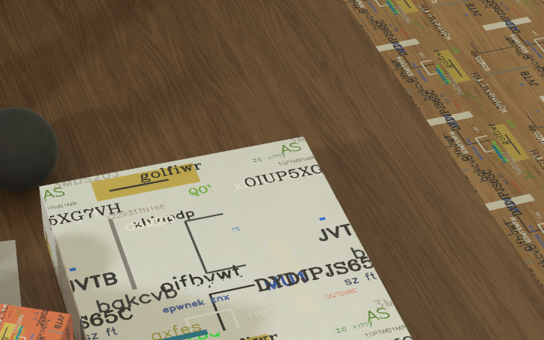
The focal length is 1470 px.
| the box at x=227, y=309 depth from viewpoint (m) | 0.998 |
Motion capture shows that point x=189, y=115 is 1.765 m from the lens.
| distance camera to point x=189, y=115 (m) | 1.765 |
